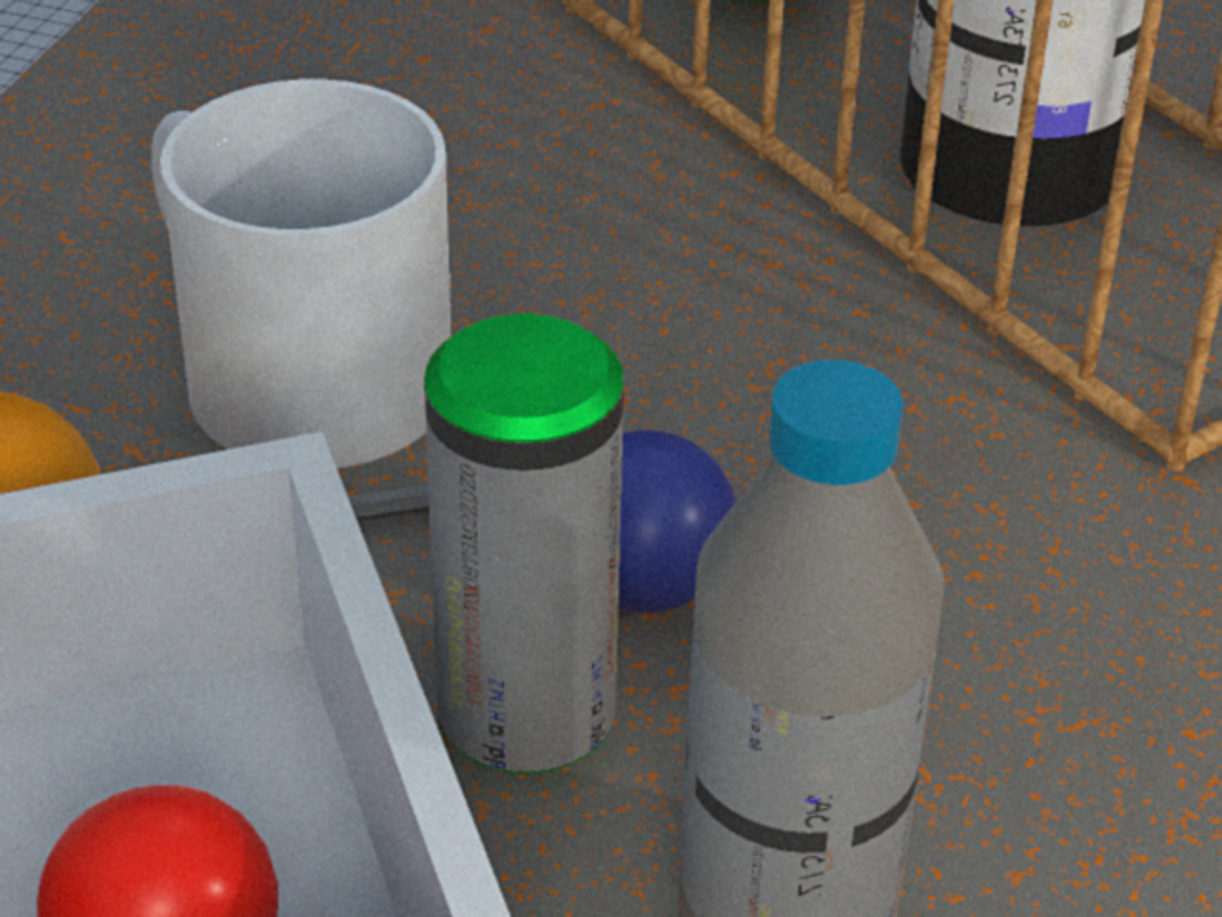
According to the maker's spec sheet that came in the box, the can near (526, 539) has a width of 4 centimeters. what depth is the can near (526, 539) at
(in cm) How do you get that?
Physical span ~ 4.0 cm (as stated)
Edge pixels: (432, 543), (619, 543)
Span in pixels = 619 - 432 = 187 px
Focal length ~ 2430 px
Distance from the camera = focal length * physical span / span in pixels = 2430 * 4.0 / 187 = 52.0 cm
